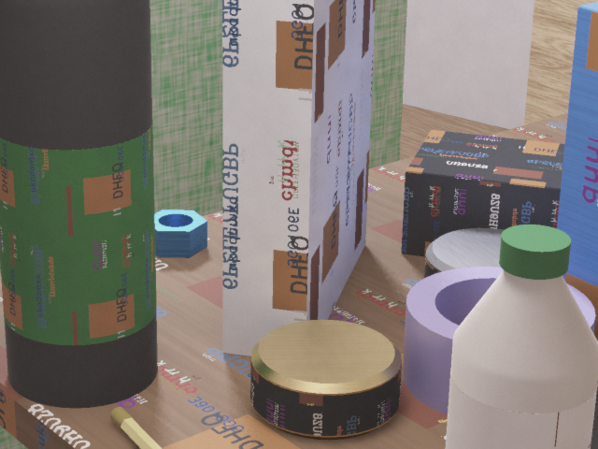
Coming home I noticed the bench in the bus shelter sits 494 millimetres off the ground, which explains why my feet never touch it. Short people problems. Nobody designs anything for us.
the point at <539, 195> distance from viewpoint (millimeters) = 982
